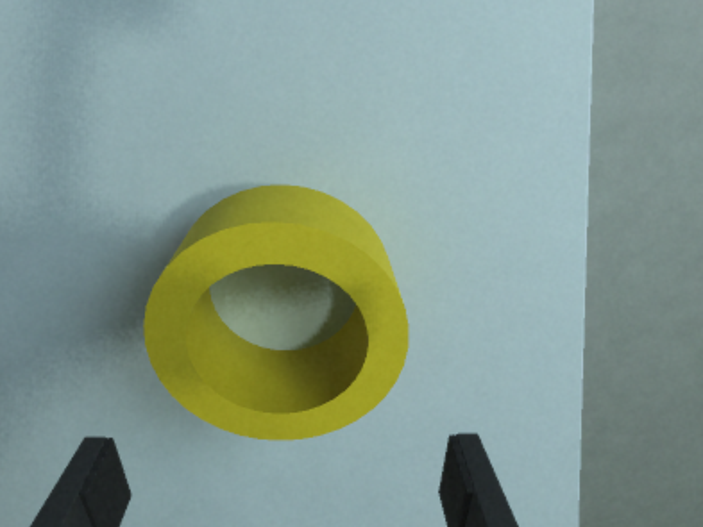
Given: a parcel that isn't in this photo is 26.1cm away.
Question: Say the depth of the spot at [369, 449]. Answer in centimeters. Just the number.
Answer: 28.8

